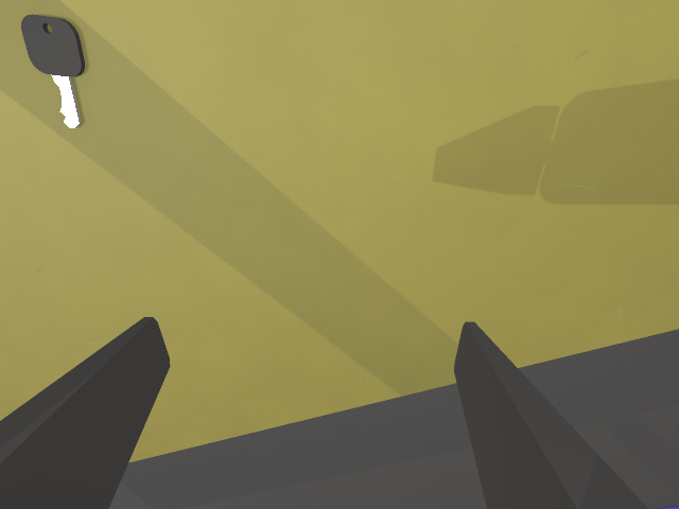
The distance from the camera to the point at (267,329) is 25.2 centimeters.
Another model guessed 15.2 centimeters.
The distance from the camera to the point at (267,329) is 25.2 centimeters.
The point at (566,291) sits 23.1 centimeters from the camera.
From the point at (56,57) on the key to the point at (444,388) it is 120.2 centimeters.
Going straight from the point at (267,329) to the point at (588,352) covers 115.2 centimeters.
